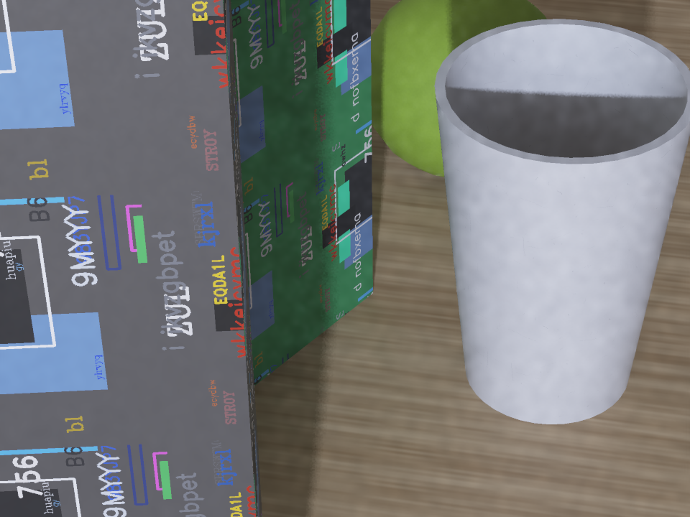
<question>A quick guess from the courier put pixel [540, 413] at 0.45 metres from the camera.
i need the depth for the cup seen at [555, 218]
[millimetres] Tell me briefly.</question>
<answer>Maybe 534 mm.</answer>
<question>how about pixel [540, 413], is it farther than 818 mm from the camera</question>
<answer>No.</answer>
